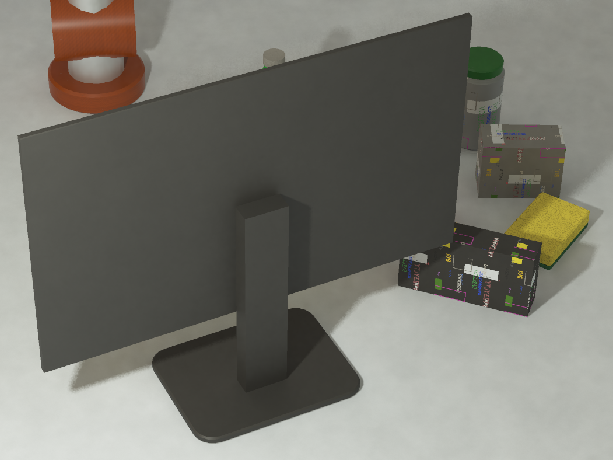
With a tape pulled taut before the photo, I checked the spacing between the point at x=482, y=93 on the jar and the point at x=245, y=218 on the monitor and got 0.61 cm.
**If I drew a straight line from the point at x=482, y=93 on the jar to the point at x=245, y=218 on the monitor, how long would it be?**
It looks closer to 0.61 metres, so I'd double-check that 0.61 cm.

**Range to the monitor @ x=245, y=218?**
about 2.06 metres

